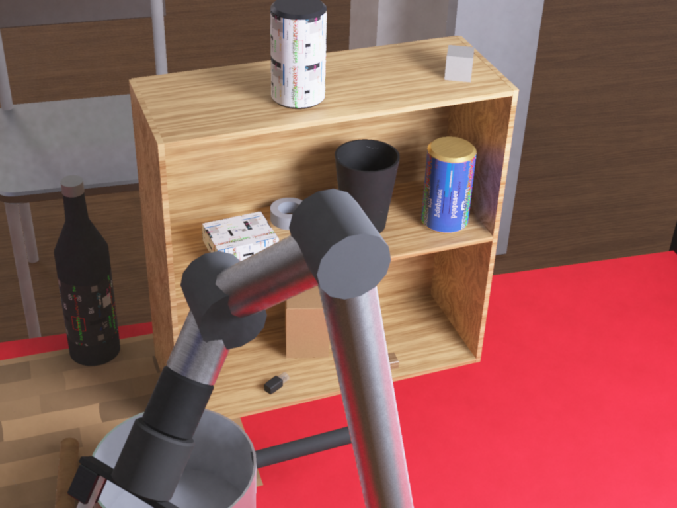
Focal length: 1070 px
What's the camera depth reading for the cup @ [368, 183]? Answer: 4.6ft
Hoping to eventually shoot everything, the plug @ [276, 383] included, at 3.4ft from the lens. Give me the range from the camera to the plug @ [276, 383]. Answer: 5ft
